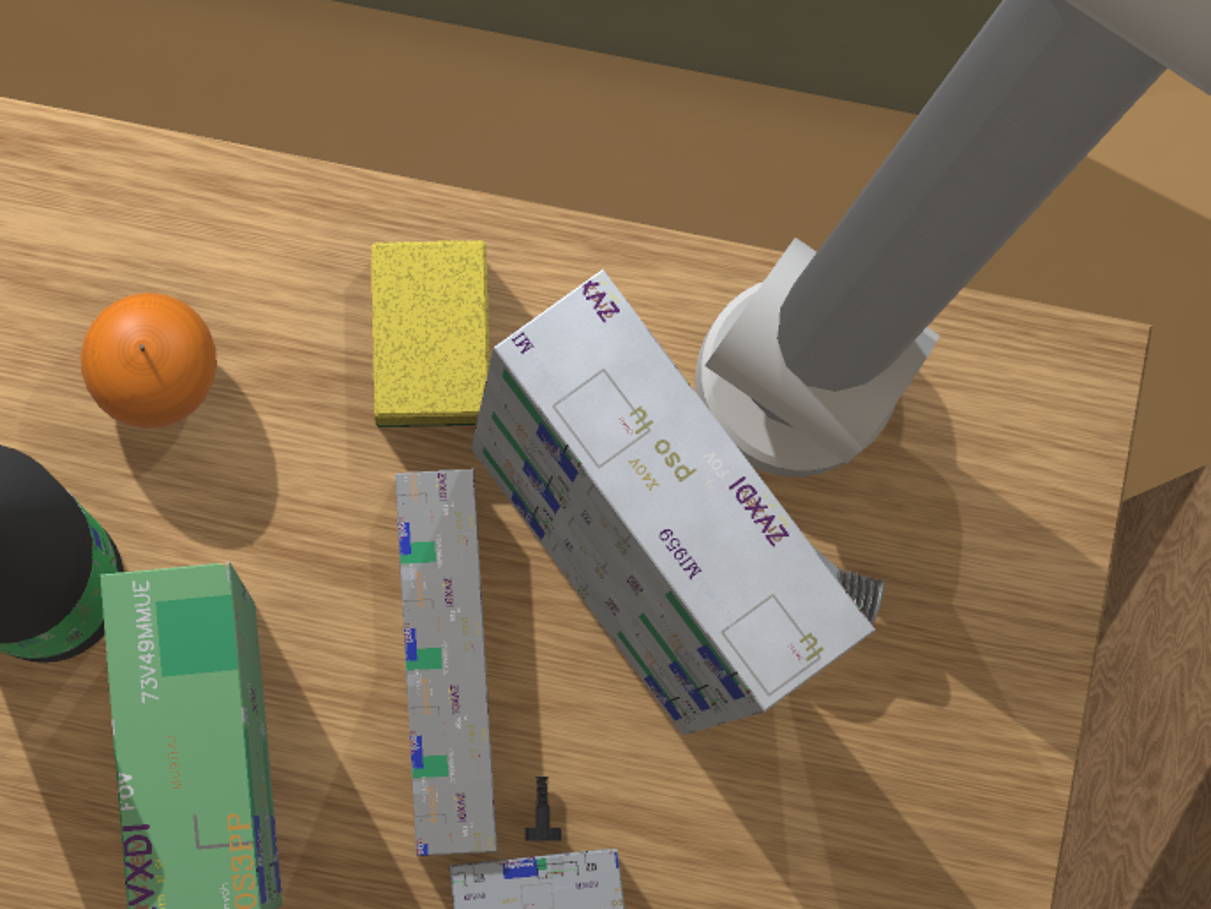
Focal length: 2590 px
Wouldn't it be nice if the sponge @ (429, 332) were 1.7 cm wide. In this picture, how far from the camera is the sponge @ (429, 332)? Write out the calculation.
Real size ~ 6.2 cm
Edges: (372, 335), (487, 332)
Size in pixels = sqrt((487 - 372)**2 + (335 - 332)**2) = 115 px
Distance from the camera = focal length * real size / size in pixels = 2590 * 6.2 / 115 = 139.6 cm
